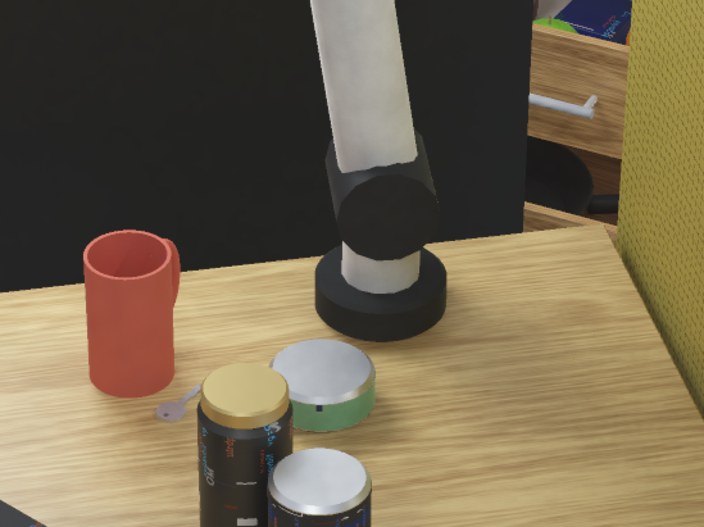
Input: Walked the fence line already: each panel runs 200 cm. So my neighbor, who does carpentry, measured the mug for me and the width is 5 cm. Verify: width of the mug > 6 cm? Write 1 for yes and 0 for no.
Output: 0
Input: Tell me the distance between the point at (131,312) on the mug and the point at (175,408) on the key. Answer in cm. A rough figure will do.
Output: 7
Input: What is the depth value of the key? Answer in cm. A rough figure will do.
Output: 179
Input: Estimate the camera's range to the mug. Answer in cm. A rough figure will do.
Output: 177
